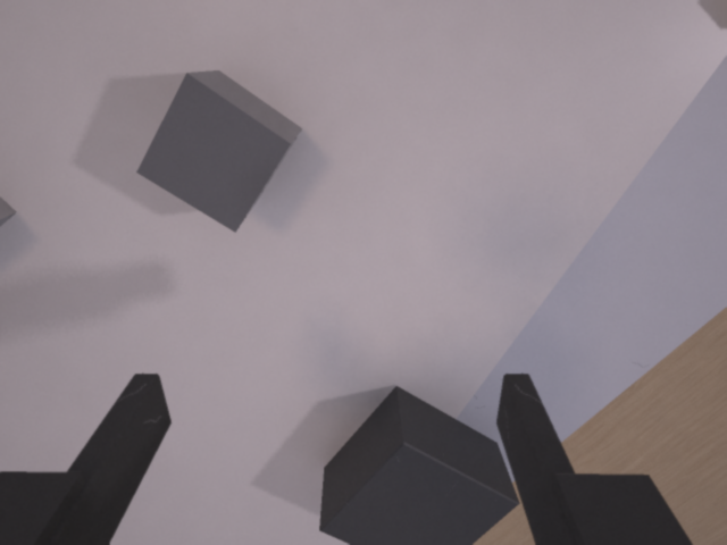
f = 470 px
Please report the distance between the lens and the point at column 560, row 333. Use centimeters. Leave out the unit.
24.8
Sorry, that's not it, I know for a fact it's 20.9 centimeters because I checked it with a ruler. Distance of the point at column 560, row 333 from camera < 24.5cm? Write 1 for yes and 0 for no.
1
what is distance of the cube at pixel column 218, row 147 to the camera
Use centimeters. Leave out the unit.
14
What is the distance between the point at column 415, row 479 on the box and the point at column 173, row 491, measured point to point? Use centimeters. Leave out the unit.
13.4
